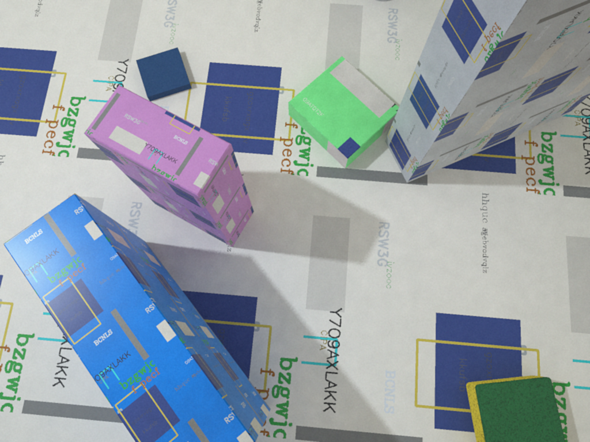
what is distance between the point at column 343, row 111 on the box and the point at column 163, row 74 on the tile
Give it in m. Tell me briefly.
Around 0.197 m, point to point.

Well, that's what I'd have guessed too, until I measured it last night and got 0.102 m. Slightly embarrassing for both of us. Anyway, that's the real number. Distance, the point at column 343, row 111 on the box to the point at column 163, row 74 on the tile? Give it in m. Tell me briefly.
It comes to 0.102 m.

